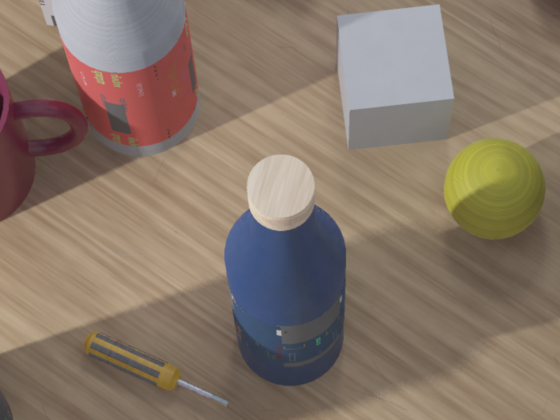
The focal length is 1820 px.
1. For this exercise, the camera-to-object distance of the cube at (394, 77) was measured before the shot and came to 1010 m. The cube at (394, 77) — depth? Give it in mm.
Roughly 1010 mm. The 1010 m figure must have the wrong number or unit.
